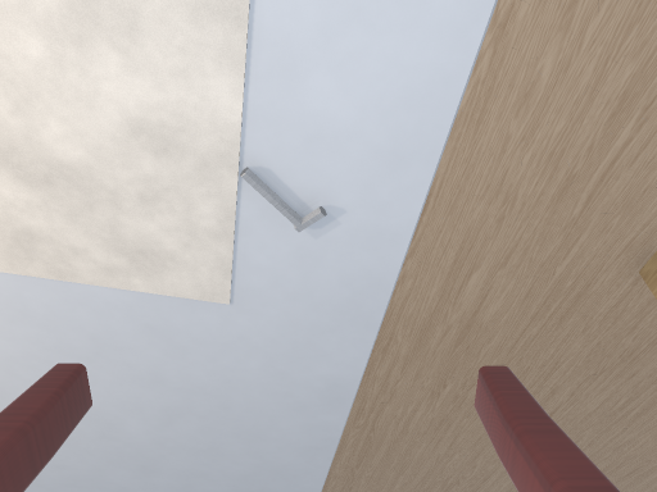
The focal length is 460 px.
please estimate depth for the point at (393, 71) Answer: 0.289 m
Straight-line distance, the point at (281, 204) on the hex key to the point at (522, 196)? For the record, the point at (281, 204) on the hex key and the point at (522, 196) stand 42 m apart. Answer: That 42 m doesn't fit this picture. I'd estimate 0.929 m.
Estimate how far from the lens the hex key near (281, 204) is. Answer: 0.352 m
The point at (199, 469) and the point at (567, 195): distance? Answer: 0.996 m
